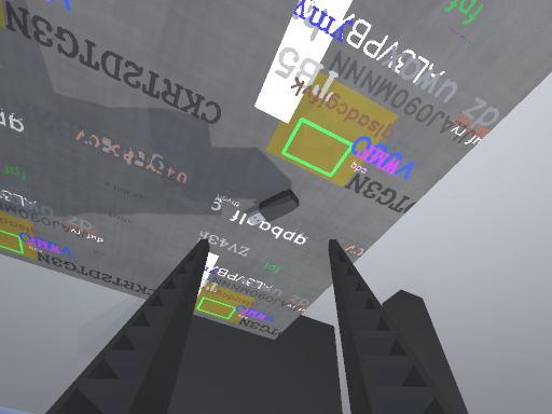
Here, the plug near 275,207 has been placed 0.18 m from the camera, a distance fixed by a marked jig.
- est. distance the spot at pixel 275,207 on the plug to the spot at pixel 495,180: 0.89 m.
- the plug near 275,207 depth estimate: 0.18 m.
